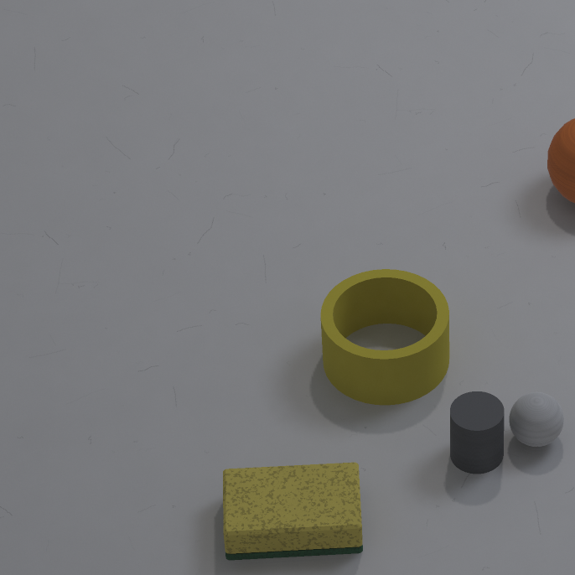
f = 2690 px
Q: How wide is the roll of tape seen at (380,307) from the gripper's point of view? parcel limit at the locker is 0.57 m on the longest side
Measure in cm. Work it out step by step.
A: Depth: about 194.6 cm
Opposite edges: (322, 337), (448, 337)
Span in the image = 448 - 322 = 126 px
Physical span = depth * span in the image / focal length = 194.6 * 126 / 2690 = 9.1 cm
